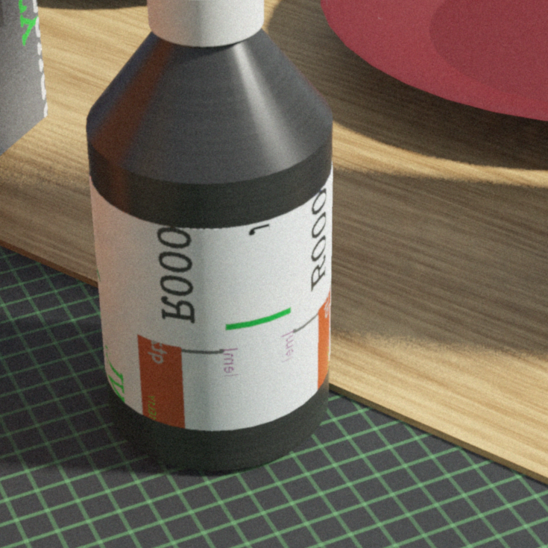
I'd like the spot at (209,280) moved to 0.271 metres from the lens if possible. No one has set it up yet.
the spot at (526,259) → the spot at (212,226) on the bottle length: 0.168 metres
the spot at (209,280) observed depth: 0.423 metres
